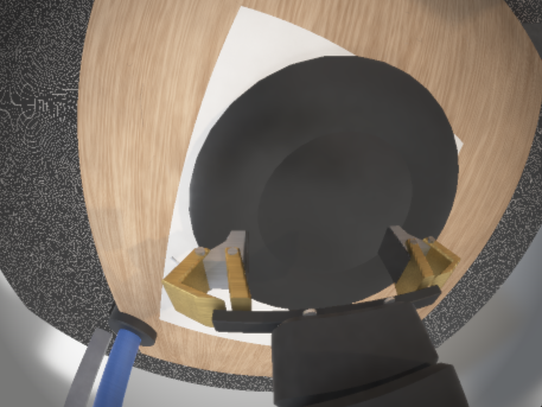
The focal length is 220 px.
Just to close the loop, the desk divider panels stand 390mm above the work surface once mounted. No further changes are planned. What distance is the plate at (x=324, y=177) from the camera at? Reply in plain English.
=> Roughly 159mm.
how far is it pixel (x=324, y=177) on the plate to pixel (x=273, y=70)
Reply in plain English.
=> It comes to 84mm.
